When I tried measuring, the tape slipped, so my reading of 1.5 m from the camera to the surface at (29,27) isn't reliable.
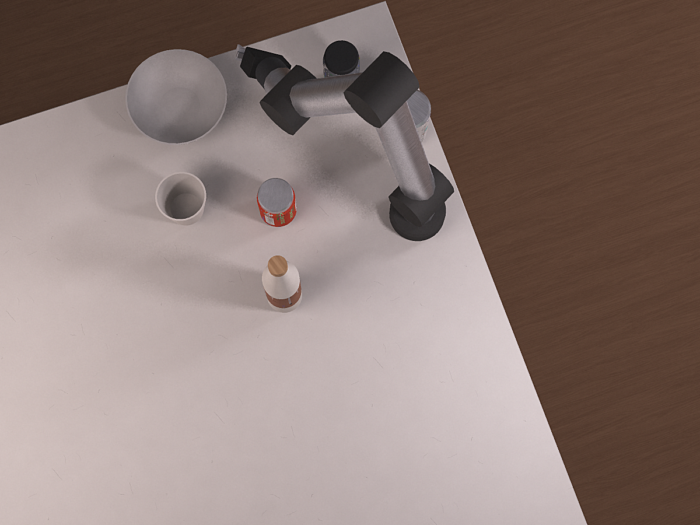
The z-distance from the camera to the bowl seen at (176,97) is 2.19 m.
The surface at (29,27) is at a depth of 3.08 m.
